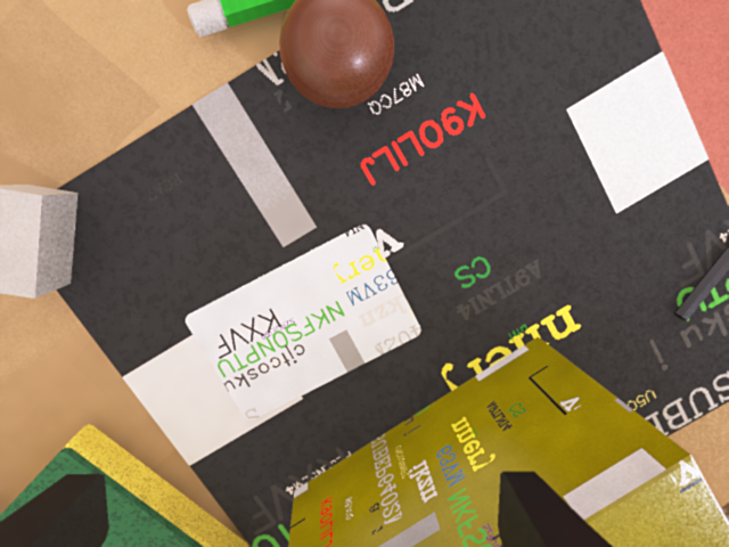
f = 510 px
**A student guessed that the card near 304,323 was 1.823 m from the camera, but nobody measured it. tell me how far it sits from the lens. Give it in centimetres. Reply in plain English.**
The card near 304,323 has a depth from the camera of 21.6 cm.

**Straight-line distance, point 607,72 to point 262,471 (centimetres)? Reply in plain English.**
The straight-line distance between point 607,72 and point 262,471 is 22.4 cm.

